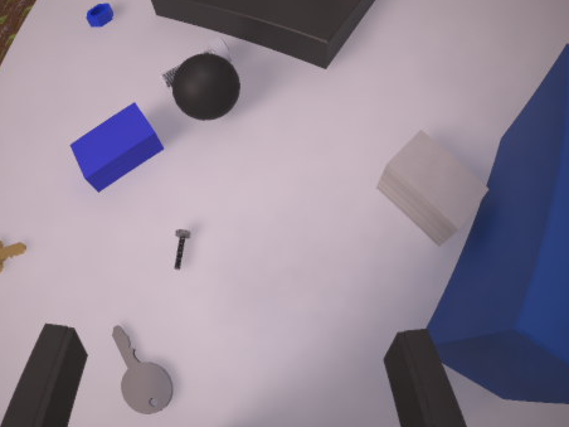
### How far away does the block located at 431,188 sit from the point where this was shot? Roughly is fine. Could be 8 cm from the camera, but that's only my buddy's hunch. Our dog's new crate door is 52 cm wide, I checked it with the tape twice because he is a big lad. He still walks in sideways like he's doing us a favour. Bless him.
15 cm

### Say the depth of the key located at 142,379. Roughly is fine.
14 cm

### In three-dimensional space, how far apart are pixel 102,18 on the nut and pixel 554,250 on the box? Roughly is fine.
30 cm

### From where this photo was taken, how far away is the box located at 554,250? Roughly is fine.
8 cm

